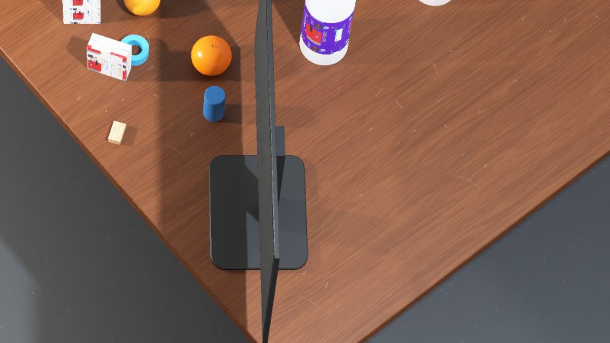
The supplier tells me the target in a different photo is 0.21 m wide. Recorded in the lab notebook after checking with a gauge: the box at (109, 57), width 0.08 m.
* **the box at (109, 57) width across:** 0.08 m
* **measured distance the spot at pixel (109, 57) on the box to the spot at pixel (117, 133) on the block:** 0.13 m
